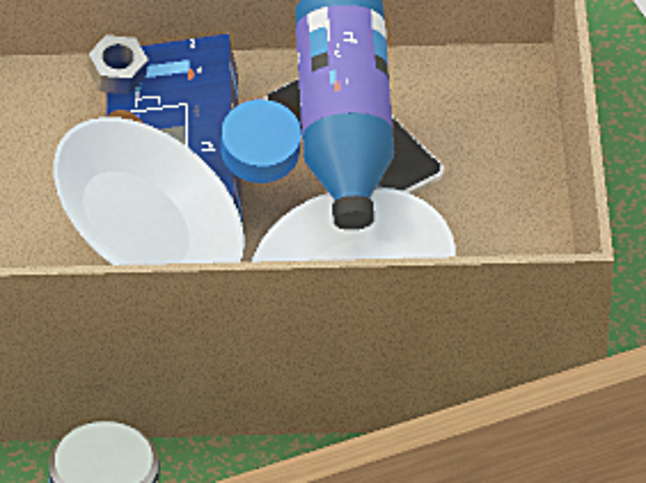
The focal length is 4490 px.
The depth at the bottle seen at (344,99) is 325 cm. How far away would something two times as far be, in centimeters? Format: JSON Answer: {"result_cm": 650}
